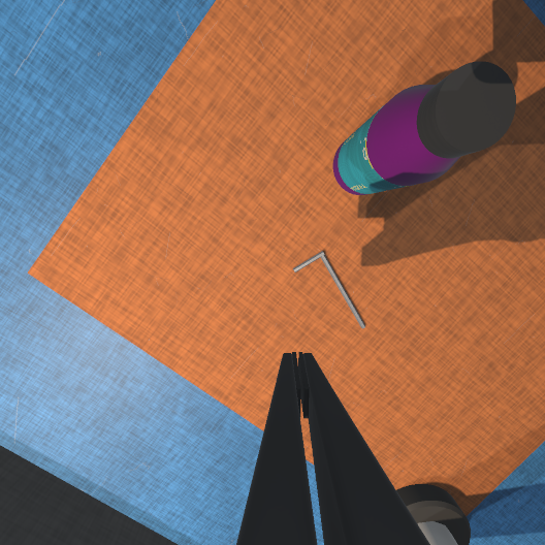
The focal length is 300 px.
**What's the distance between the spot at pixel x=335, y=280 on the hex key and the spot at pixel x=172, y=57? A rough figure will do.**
20 cm

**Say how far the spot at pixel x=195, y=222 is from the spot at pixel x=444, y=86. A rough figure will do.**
18 cm

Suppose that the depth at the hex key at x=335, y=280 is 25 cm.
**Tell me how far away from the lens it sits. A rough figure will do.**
25 cm

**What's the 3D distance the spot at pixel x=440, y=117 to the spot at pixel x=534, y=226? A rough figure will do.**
22 cm

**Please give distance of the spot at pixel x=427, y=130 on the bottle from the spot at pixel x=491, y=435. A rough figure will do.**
32 cm

